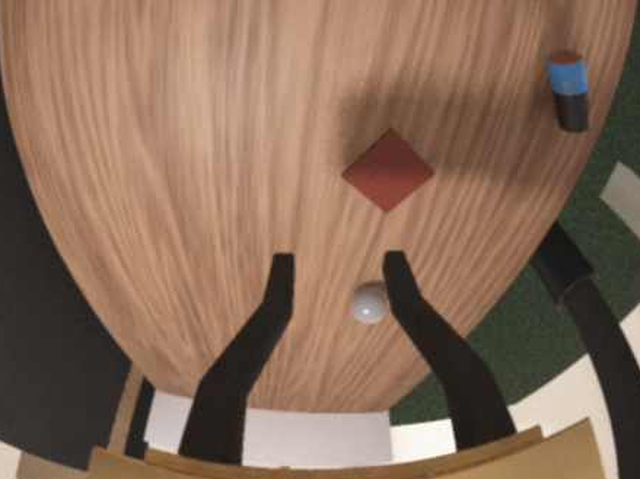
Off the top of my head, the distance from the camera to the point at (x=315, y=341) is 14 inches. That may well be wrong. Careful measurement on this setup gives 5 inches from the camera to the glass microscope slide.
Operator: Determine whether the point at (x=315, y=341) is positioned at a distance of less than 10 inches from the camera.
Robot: No.
